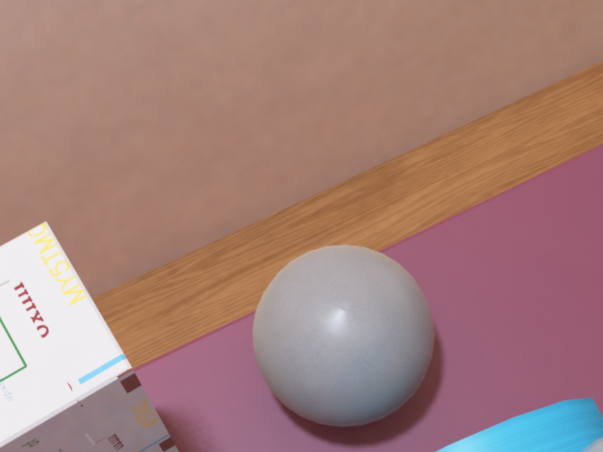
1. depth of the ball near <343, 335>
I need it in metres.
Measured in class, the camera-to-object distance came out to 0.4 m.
That's given as 0.4 m.
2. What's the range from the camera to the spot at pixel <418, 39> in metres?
Depth: 1.09 m.
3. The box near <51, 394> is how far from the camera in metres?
0.27 m.
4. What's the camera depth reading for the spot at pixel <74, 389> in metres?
That's 0.27 m.
